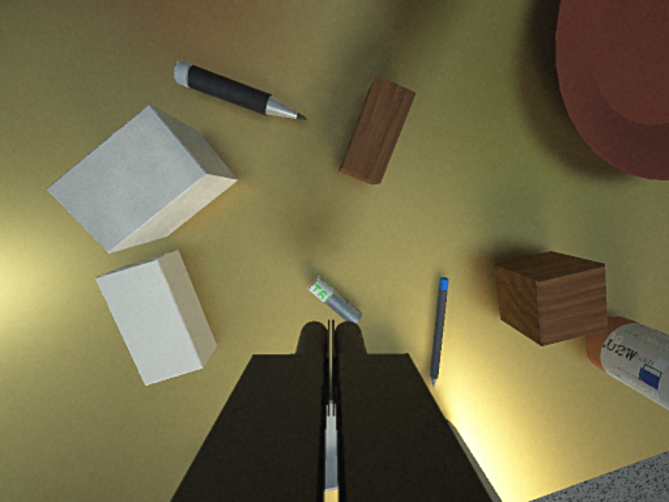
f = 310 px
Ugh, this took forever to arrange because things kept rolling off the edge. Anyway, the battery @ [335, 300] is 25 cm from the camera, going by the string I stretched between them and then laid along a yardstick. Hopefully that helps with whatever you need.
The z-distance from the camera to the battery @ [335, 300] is 25 cm.
